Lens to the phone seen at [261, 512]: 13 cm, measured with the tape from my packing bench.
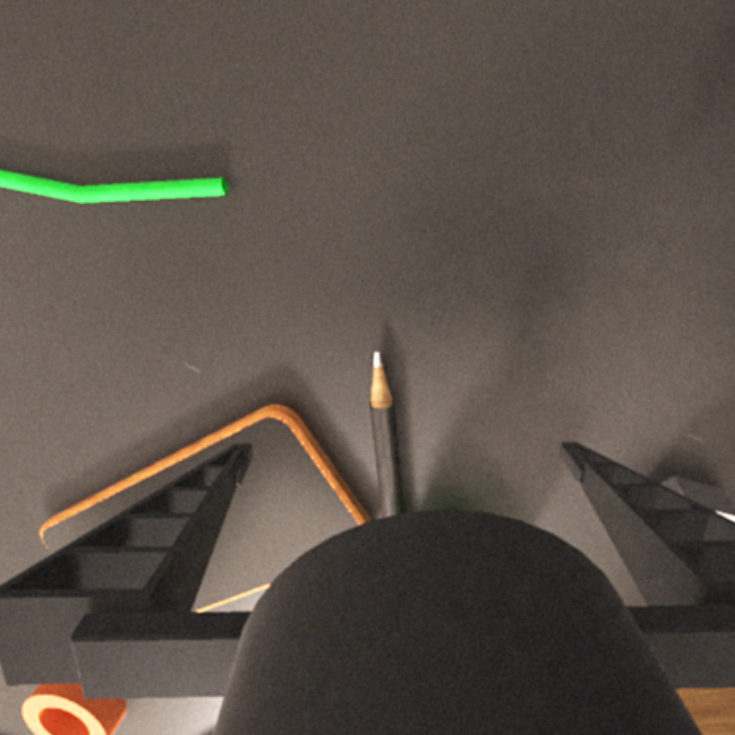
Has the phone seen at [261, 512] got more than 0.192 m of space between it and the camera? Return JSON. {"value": false}
